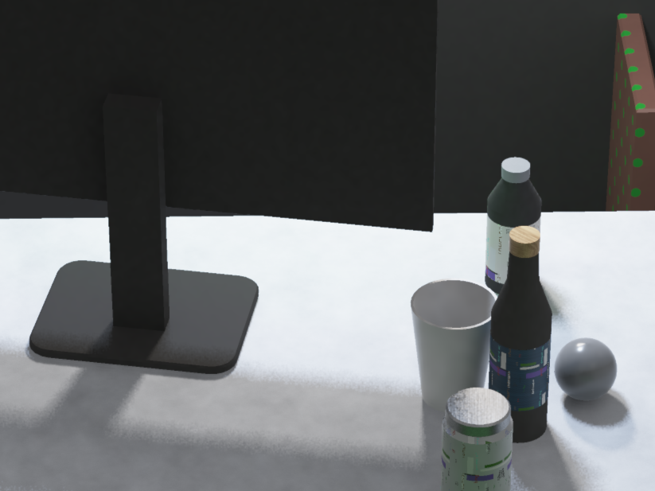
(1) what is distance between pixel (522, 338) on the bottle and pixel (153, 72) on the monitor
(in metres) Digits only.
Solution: 0.45
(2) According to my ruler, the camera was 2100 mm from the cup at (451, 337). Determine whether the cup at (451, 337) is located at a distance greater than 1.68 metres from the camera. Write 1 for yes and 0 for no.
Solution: 1
